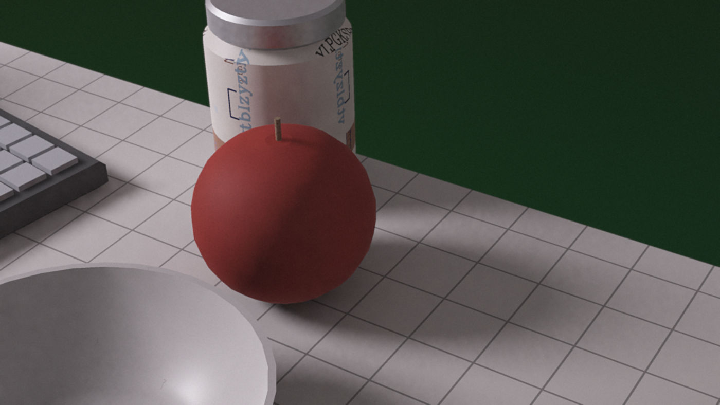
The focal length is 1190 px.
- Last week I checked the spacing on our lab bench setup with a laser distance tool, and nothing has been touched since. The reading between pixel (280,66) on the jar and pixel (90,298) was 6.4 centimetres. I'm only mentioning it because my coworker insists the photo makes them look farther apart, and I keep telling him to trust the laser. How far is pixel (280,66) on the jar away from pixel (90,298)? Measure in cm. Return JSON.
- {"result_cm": 6.4}
